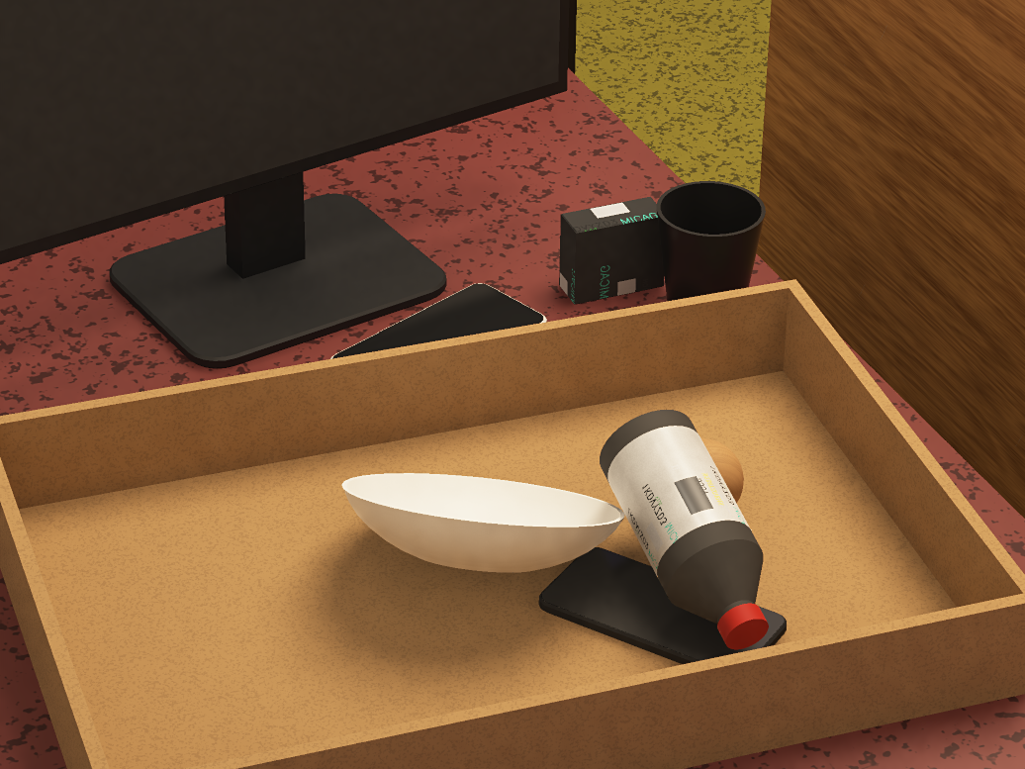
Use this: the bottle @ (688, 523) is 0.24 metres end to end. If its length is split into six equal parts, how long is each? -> 0.04 metres.
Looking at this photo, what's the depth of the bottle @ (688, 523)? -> 2.81 metres.
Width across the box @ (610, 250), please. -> 0.11 metres.
